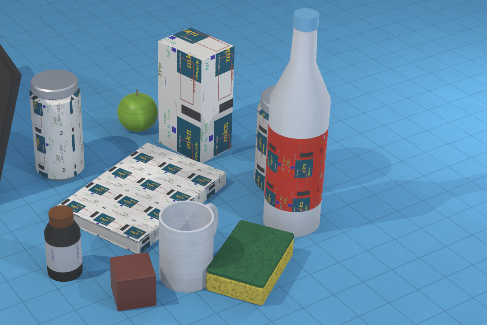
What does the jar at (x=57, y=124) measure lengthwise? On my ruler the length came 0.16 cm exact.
That 0.16 cm doesn't fit this picture. I'd estimate 0.16 m.
